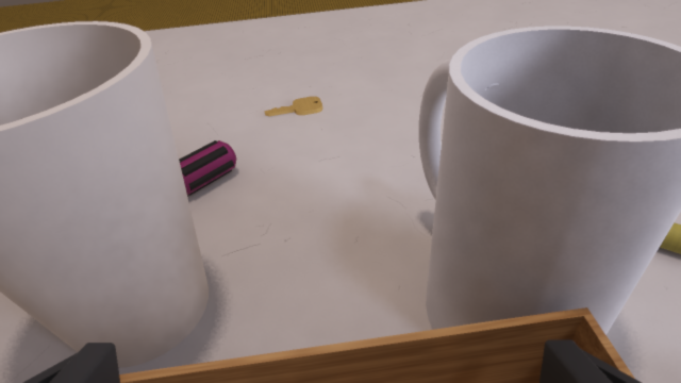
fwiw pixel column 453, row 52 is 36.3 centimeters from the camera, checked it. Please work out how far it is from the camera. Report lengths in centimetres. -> 36.3 centimeters
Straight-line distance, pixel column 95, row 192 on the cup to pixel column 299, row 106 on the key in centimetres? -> around 20.4 centimeters
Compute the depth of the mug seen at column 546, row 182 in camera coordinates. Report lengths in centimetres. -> around 9.2 centimeters
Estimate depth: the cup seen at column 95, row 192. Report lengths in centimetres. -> around 10.8 centimeters
